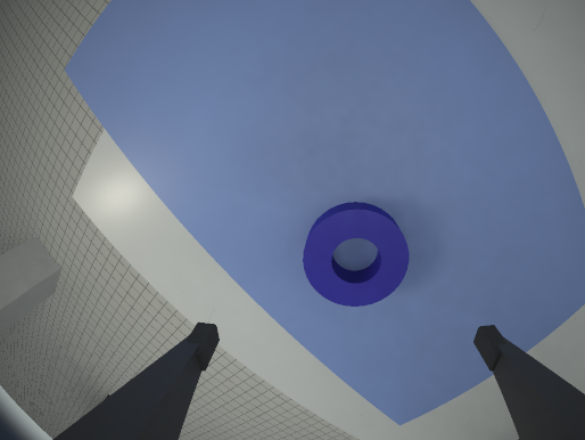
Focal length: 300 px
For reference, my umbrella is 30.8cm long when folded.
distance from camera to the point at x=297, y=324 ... 22.9cm.
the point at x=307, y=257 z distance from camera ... 18.9cm.
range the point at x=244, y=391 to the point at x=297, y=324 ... 111cm.
